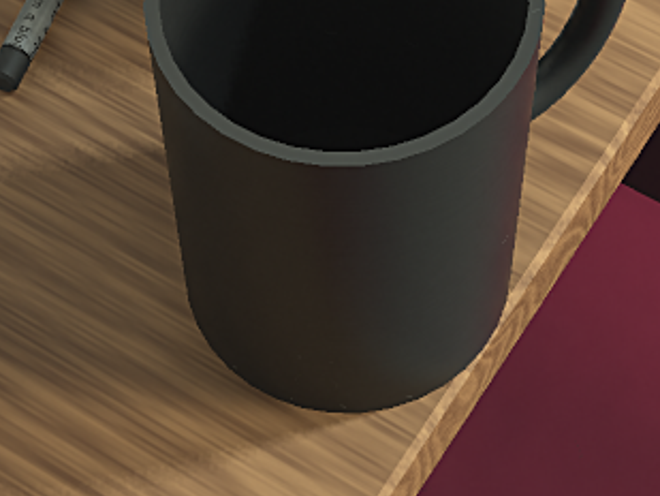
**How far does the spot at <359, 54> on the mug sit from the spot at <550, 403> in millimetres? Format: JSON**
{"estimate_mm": 940}

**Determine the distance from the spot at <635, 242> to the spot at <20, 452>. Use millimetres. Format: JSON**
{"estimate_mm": 1017}

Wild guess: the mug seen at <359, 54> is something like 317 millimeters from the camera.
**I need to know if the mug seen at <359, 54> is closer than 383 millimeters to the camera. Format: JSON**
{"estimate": false}

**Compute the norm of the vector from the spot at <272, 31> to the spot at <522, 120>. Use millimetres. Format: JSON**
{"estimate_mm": 80}

